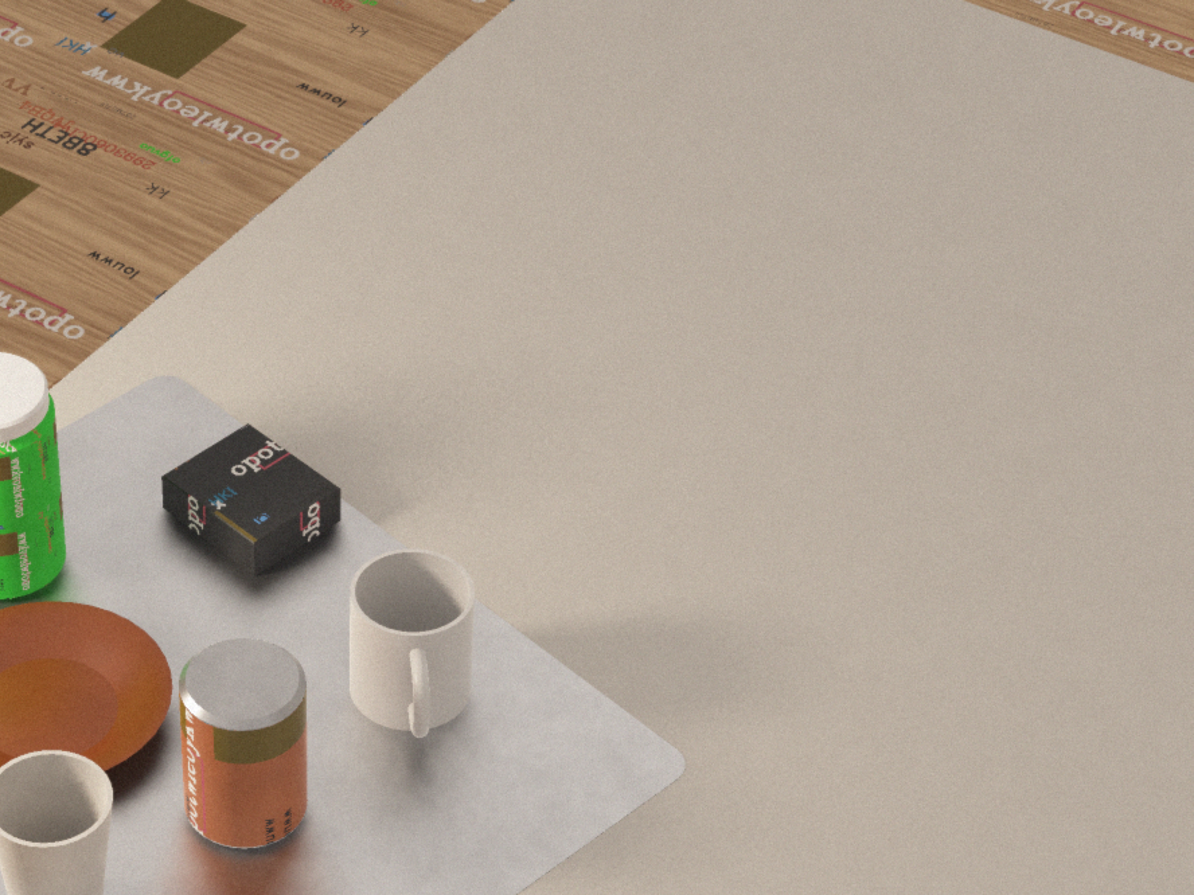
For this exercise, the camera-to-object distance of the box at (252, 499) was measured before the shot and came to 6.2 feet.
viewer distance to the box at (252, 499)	6.2 feet.
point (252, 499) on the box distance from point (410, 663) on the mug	0.7 feet.
